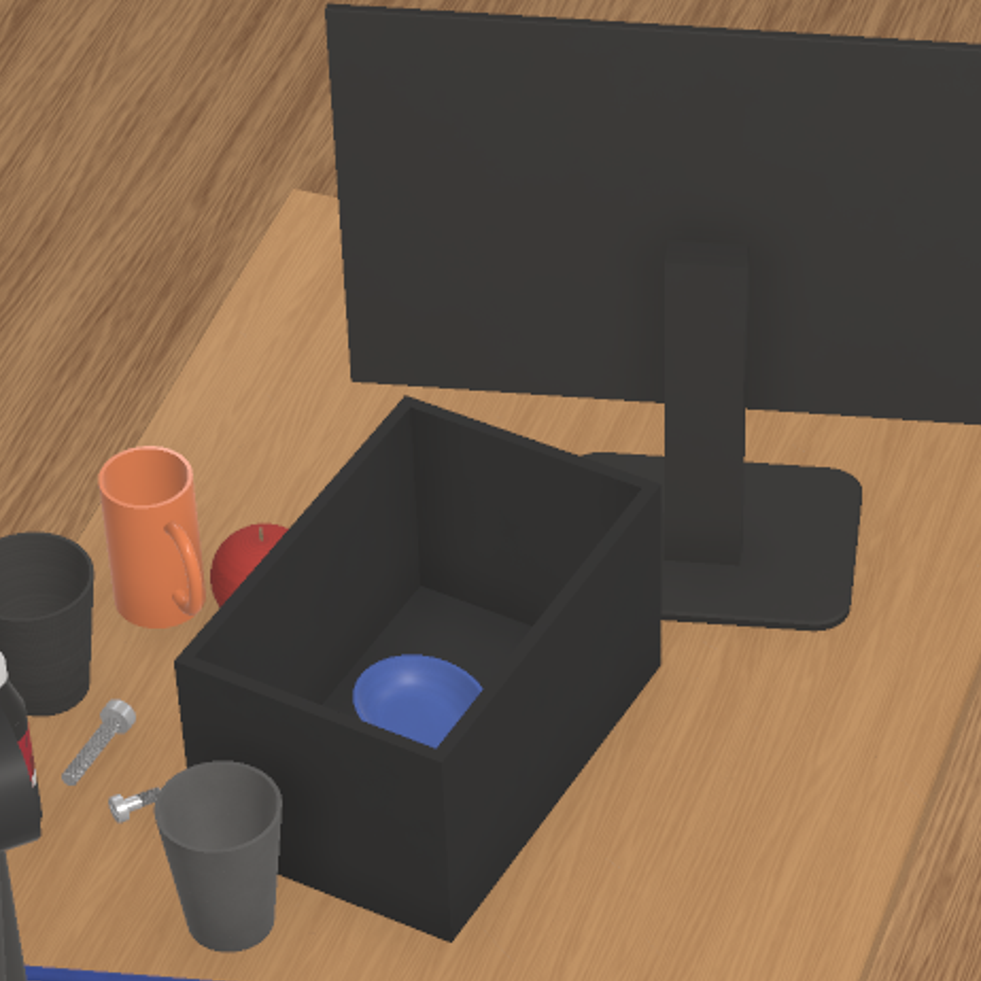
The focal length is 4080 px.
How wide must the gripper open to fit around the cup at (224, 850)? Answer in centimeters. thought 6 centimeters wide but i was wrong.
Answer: 7 centimeters
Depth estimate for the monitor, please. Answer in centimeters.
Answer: 275 centimeters
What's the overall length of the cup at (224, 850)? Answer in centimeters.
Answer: 12 centimeters
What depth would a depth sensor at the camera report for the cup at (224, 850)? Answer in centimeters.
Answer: 261 centimeters
